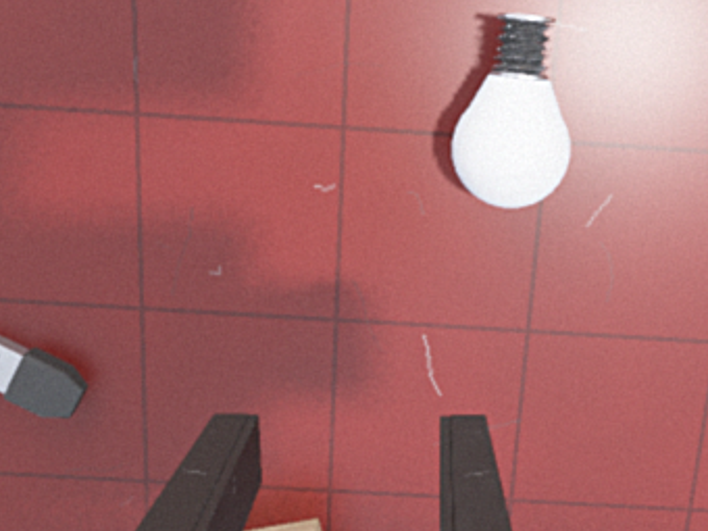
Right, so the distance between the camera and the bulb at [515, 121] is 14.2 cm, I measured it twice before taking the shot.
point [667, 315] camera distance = 17.2 cm
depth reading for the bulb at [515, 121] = 14.2 cm
